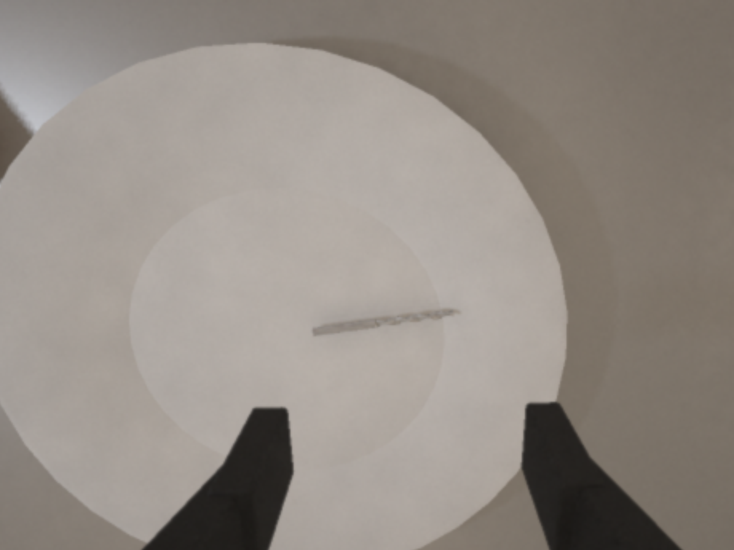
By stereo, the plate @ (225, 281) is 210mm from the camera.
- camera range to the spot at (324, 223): 200mm
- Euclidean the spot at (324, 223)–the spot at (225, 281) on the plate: 50mm
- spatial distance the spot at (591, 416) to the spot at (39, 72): 279mm
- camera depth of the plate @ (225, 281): 210mm
